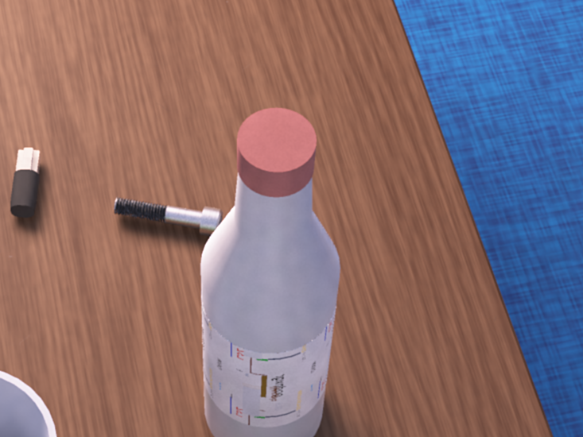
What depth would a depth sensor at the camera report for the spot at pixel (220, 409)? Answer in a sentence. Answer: The depth of the spot at pixel (220, 409) is 711mm.
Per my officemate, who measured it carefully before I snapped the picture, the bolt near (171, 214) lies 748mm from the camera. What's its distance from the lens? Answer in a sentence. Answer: The z-distance from the camera to the bolt near (171, 214) is 748mm.
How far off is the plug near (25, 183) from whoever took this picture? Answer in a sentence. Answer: The distance between the lens and the plug near (25, 183) is 753mm.
